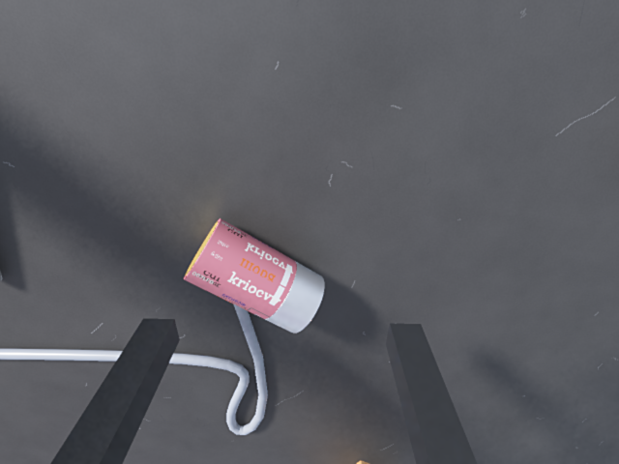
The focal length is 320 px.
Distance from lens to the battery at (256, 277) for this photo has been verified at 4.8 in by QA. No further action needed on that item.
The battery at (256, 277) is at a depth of 4.8 in.
